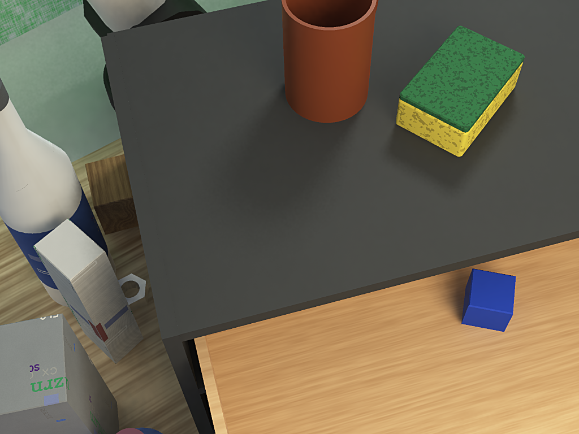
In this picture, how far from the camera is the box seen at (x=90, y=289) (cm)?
approx. 66.4 cm
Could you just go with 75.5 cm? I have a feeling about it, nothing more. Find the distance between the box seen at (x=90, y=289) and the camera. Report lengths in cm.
approx. 66.4 cm
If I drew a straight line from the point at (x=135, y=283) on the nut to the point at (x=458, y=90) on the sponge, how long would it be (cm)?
approx. 39.9 cm
